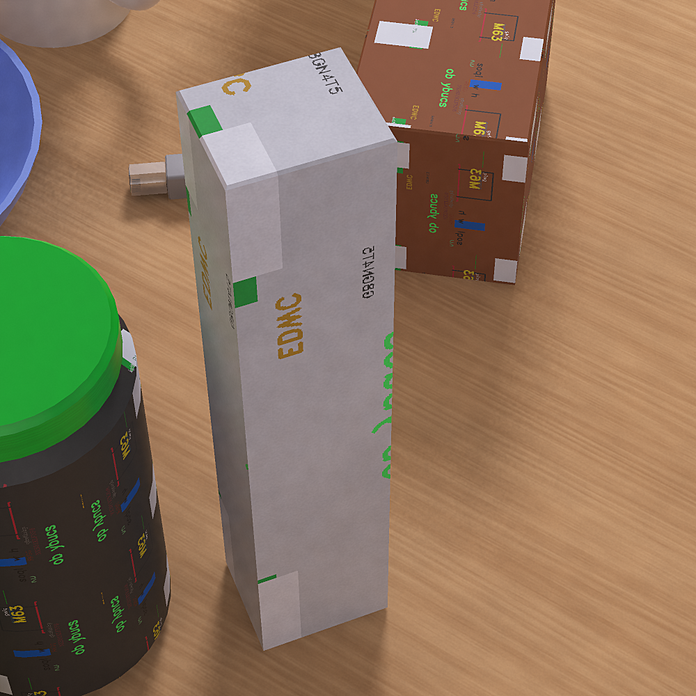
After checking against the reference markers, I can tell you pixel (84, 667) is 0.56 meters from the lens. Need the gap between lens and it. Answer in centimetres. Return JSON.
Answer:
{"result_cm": 56}
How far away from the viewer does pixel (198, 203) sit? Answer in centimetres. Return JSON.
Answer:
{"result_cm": 46}
